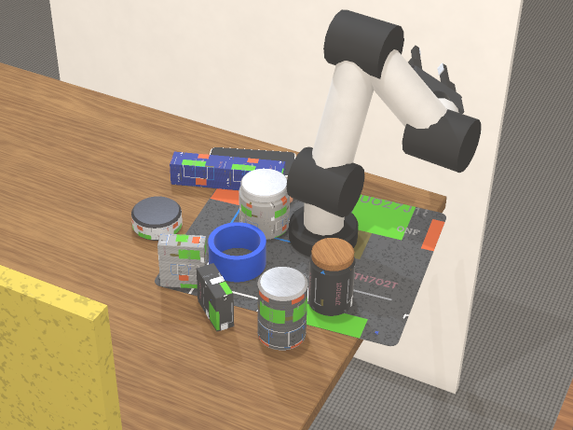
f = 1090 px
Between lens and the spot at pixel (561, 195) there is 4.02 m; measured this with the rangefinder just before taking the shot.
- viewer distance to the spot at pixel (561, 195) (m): 4.02
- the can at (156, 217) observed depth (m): 2.25
